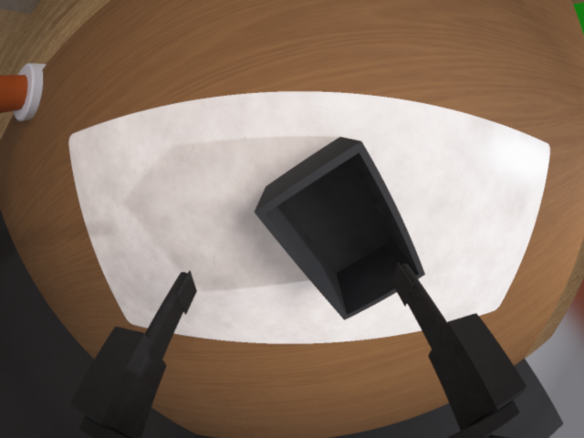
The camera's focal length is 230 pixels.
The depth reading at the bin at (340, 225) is 217mm.
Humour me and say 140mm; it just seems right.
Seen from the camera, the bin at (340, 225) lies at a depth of 217mm.
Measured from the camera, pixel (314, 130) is 186mm away.
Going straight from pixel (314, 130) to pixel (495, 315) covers 473mm.
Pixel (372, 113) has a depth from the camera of 178mm.
